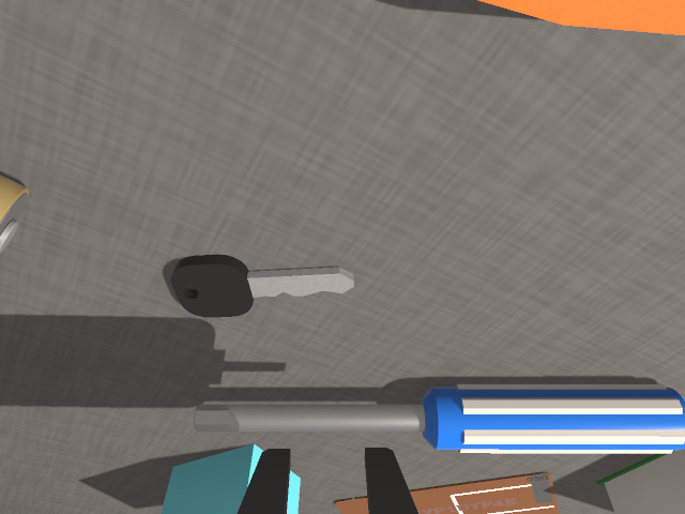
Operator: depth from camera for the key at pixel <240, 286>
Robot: 12.1 cm
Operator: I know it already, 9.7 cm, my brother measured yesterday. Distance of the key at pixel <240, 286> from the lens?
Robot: 9.7 cm
